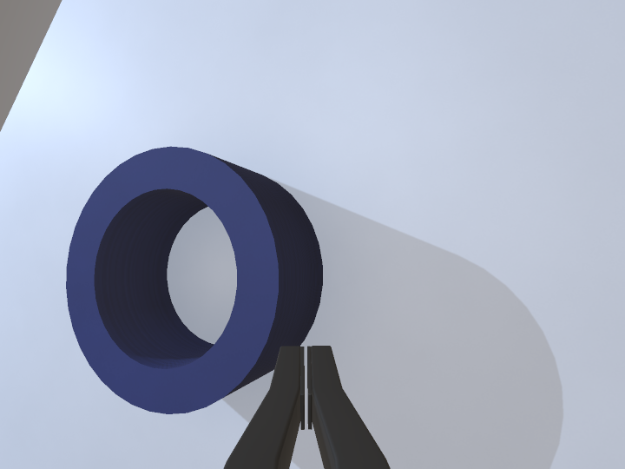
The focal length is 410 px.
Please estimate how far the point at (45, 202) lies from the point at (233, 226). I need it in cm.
18.4 centimetres
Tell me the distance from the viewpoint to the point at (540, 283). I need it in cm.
16.5 centimetres
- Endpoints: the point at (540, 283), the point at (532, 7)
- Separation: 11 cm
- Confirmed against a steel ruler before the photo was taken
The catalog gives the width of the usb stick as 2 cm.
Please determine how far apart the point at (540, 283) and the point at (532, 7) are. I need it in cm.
11 centimetres
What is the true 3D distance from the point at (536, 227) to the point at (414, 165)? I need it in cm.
5.4 centimetres
